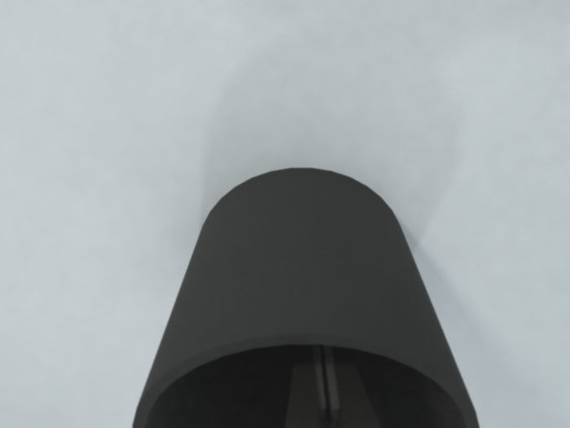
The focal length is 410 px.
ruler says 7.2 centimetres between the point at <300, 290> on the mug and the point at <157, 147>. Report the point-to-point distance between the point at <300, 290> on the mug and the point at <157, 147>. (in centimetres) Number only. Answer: 7.2
